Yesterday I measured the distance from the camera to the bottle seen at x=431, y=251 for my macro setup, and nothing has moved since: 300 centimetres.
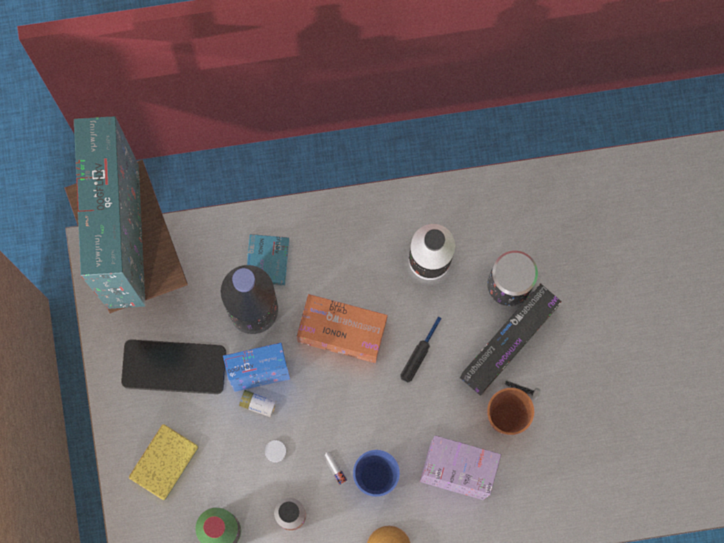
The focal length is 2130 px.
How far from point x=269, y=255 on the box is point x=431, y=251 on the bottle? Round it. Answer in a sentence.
The 3D distance between point x=431, y=251 on the bottle and point x=269, y=255 on the box comes to 27 centimetres.
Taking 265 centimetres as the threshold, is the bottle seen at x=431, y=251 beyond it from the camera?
yes
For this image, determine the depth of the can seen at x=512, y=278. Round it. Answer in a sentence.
The range from the camera to the can seen at x=512, y=278 is 303 centimetres.
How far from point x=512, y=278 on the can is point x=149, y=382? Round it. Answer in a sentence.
The straight-line distance between point x=512, y=278 on the can and point x=149, y=382 is 55 centimetres.
